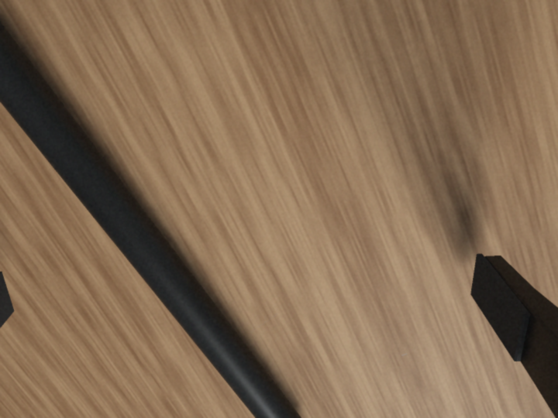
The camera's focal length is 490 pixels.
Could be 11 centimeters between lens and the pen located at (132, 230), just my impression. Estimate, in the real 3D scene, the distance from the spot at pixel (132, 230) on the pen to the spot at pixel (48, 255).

2.8 centimeters

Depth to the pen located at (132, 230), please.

10.2 centimeters

